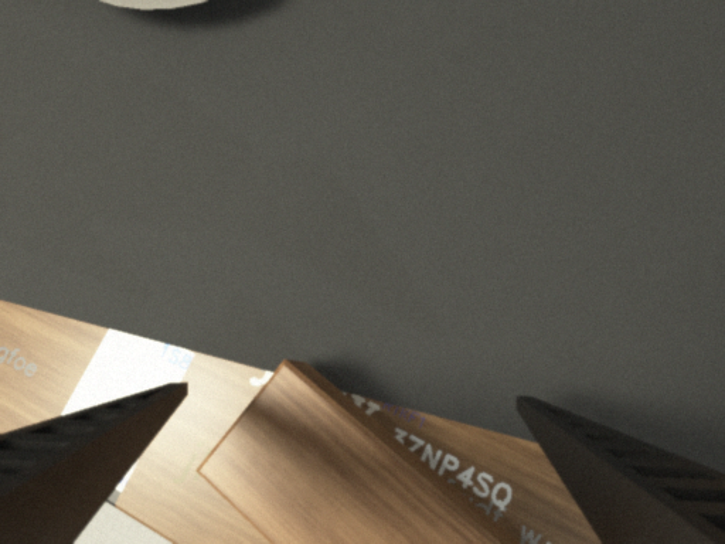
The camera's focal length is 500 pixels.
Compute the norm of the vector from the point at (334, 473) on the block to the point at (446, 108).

approximately 14.5 cm

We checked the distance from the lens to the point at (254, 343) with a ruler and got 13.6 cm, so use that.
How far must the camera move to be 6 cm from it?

7.6 cm

